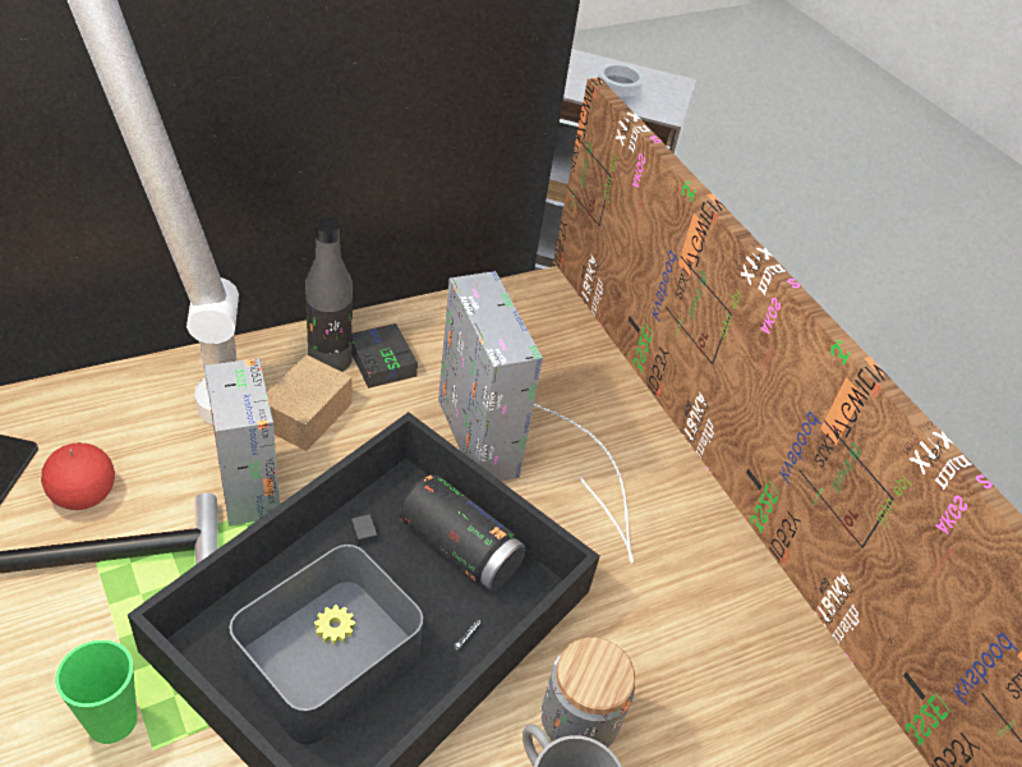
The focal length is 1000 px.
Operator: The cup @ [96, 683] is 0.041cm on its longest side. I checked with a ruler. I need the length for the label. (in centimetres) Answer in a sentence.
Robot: I think there's been a mix-up: it looks like 10.3cm, not 0.041cm.
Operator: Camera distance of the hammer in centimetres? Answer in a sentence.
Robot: The camera is 111.6cm from the hammer.
